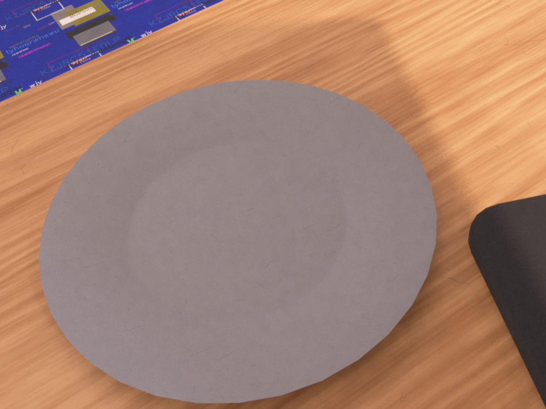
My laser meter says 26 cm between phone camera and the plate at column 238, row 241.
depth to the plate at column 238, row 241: 26 cm
